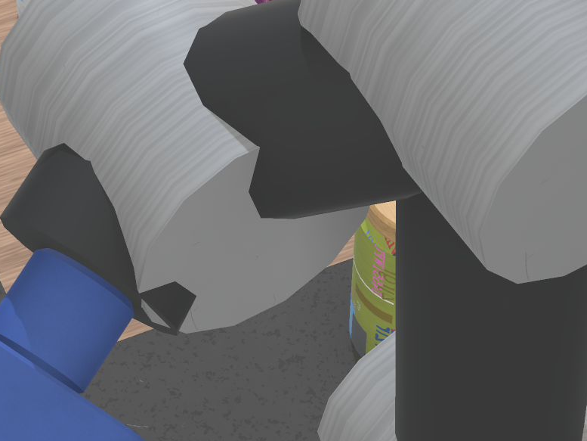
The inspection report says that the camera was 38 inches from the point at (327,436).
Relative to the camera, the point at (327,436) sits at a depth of 38 inches.
